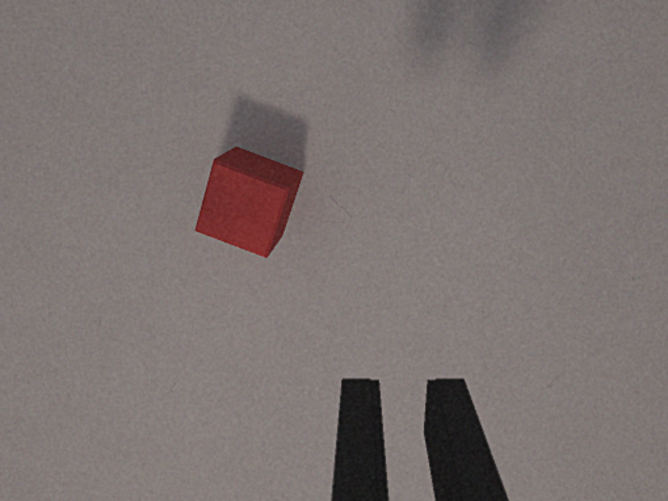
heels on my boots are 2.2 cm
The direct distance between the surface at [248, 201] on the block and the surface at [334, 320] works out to 7 cm.
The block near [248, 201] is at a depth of 20 cm.
